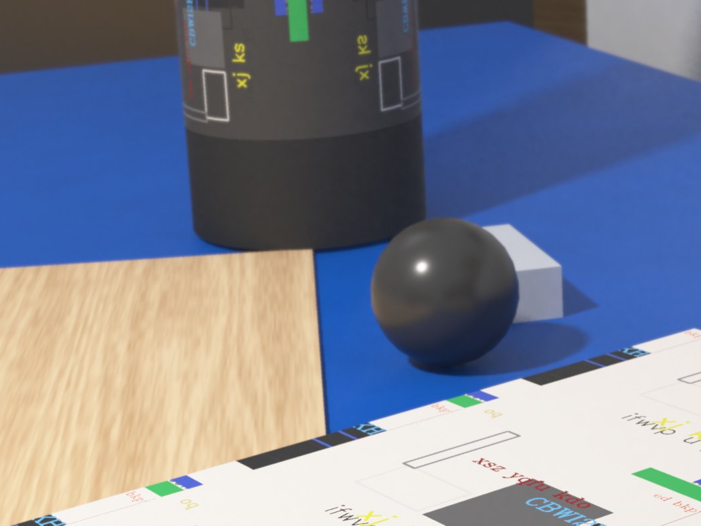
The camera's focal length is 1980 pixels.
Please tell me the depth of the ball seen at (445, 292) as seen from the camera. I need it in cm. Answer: 54.8
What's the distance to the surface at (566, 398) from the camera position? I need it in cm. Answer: 44.6
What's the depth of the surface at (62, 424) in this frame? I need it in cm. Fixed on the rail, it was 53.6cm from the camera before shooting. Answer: 53.6
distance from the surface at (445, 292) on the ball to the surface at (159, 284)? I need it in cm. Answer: 15.1
